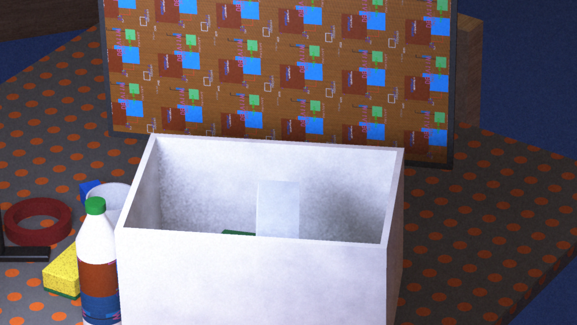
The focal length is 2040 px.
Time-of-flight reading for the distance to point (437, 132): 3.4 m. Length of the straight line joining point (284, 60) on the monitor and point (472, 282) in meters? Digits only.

0.49

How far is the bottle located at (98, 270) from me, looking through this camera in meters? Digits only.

3.24

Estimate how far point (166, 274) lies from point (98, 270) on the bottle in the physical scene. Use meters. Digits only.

0.14

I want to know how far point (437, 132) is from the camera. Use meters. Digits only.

3.4

